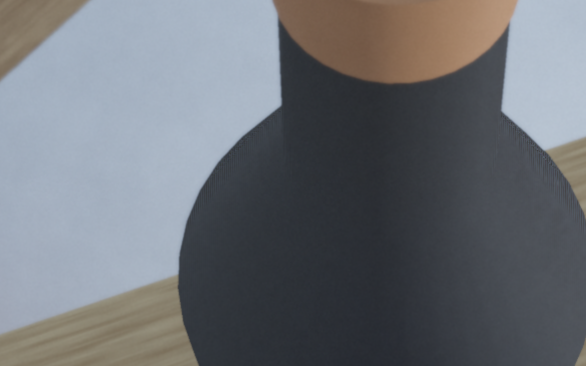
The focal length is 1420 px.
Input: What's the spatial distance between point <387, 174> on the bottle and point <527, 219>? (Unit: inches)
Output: 1.8 inches
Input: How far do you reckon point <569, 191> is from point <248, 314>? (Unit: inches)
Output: 2.6 inches
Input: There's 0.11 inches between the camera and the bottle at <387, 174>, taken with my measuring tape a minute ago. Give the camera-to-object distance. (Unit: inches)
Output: 0.11 inches can't be right. It looks like about 7.2 inches.
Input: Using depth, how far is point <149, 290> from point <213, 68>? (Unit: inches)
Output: 21.7 inches
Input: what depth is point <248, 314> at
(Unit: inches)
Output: 9.1 inches
